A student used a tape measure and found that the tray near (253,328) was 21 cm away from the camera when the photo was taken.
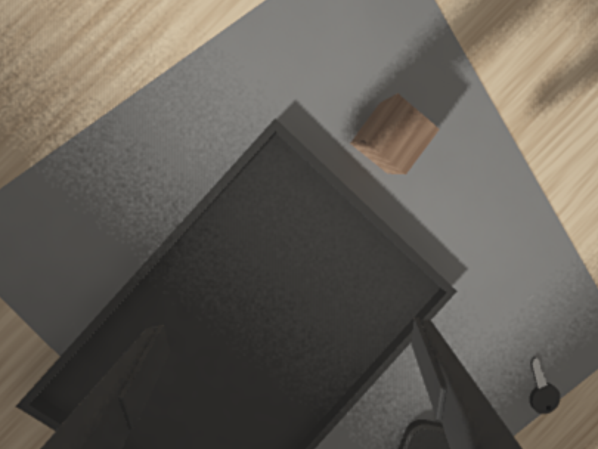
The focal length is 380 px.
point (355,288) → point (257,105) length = 11.3 cm
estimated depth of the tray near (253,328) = 21 cm
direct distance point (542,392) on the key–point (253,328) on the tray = 19.2 cm
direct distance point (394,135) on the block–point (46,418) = 22.4 cm
